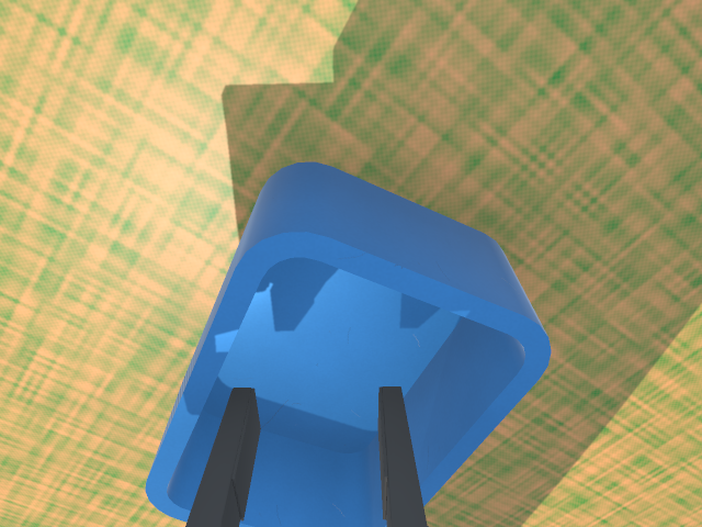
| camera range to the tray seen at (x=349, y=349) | 6.4 inches |
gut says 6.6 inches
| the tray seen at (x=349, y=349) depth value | 6.4 inches |
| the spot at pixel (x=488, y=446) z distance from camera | 7.6 inches |
